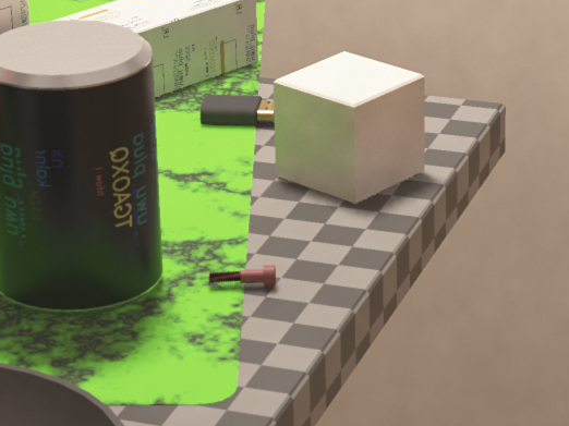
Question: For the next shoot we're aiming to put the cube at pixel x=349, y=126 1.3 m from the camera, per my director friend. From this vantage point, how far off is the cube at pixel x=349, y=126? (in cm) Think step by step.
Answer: Physical span ~ 7.1 cm
Endpoints: (275, 127), (424, 127)
Span in pixels = 424 - 275 = 149 px
Focal length ~ 2430 px
Depth = focal length * physical span / span in pixels = 2430 * 7.1 / 149 = 115.8 cm
